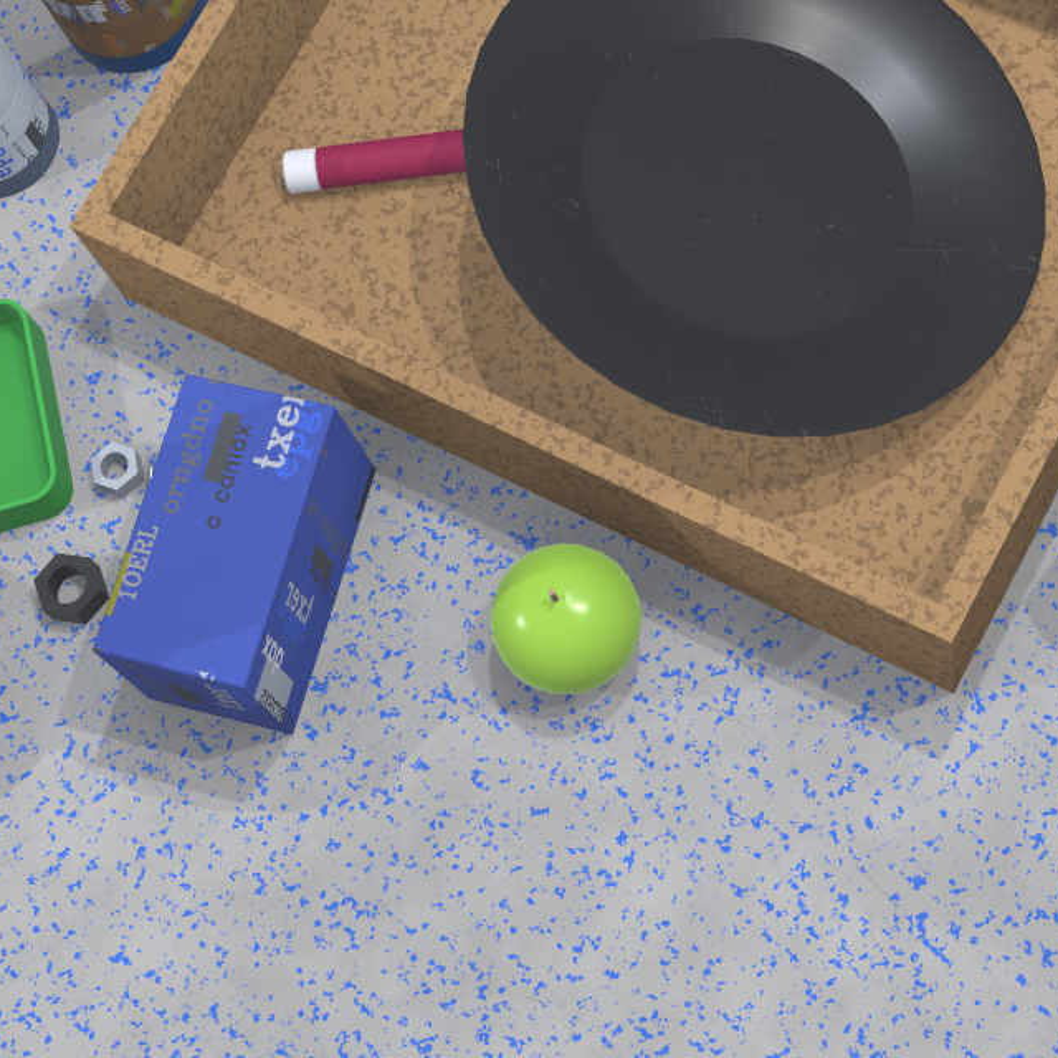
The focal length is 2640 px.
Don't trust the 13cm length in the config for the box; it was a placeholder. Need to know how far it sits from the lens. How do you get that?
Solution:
Real span ~ 13.5 cm
Edges: (187, 708), (285, 396)
Apparent span = sqrt((285 - 187)**2 + (708 - 396)**2) = 327 px
Distance from the camera = focal length * real span / apparent span = 2640 * 13.5 / 327 = 109.0 cm
